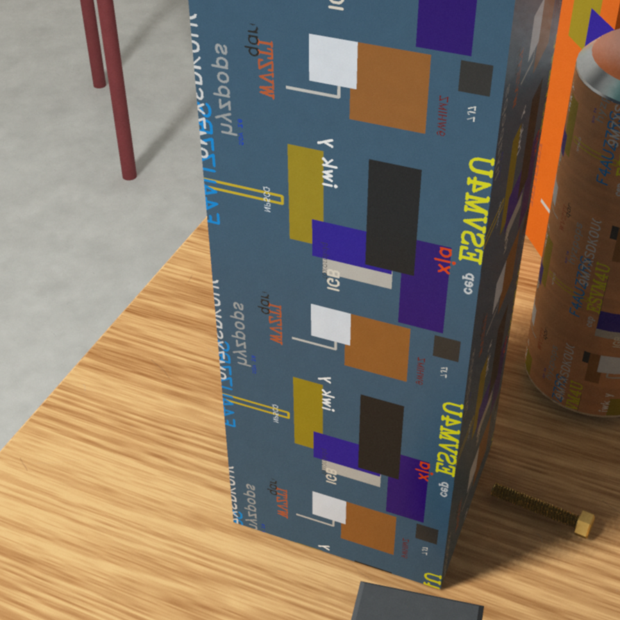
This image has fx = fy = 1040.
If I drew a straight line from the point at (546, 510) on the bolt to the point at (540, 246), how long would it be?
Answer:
approx. 5.8 inches
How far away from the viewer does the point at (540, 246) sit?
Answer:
approx. 18 inches
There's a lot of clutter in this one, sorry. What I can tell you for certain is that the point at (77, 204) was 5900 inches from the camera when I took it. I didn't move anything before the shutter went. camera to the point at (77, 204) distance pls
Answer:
Roughly 76.3 inches. The 5900 inches figure must have the wrong number or unit.
